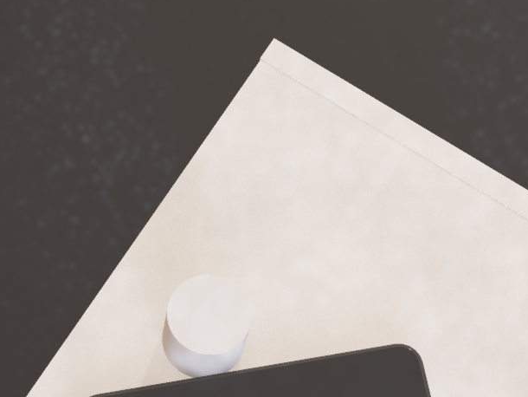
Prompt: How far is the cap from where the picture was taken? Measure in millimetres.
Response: Around 1115mm.

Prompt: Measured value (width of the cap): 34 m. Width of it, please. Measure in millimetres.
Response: I think there's been a mix-up: it looks like 34mm, not 34 m.

